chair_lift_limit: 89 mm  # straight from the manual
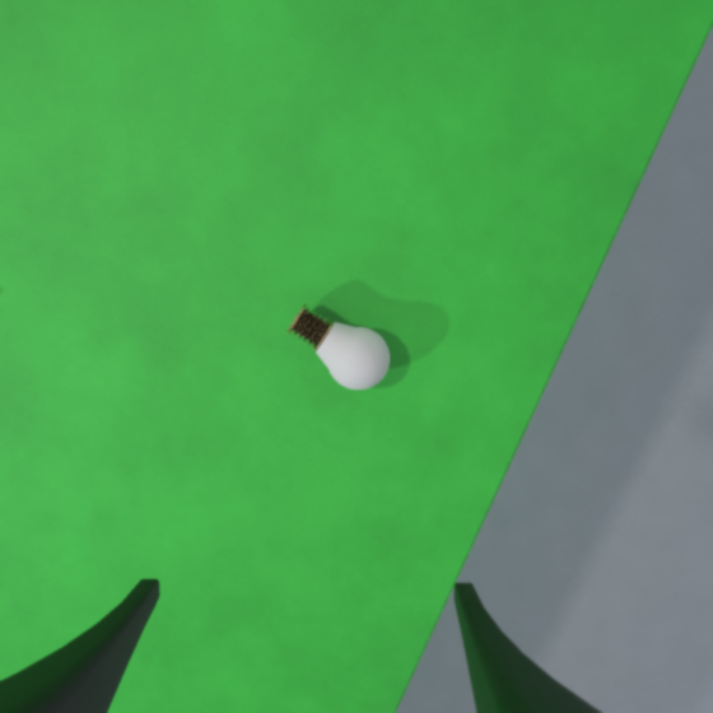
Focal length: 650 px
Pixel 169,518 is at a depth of 348 mm.
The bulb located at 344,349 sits 299 mm from the camera.
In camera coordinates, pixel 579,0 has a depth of 291 mm.
